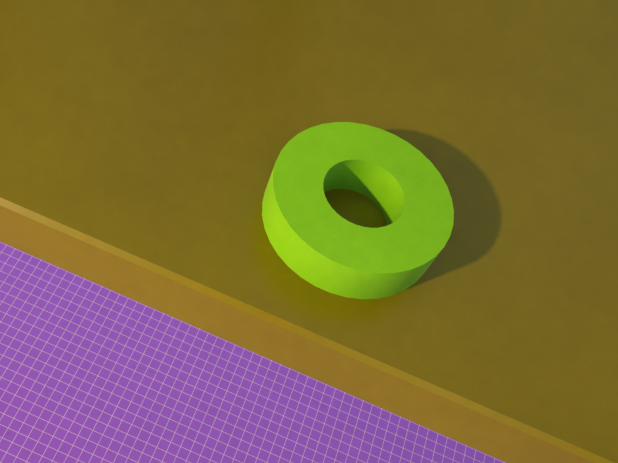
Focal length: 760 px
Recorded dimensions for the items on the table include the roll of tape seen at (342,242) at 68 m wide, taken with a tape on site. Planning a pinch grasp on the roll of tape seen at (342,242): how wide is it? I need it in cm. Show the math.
68 m can't be right, so I'll go by the picture.
Depth ≈ 28.2 cm
Opposite edges: (271, 173), (442, 248)
Apparent size = sqrt((442 - 271)^2 + (248 - 173)^2) = 187 px
True size = depth * apparent size / focal length = 28.2 * 187 / 760 = 6.9 cm
